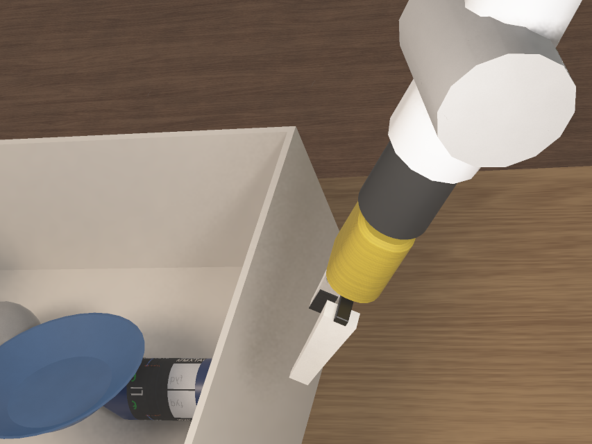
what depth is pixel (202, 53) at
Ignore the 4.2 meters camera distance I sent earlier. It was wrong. Somewhere near 3.2 meters.
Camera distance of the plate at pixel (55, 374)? Estimated at 1.47 meters.
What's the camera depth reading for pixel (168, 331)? Close to 1.54 meters.
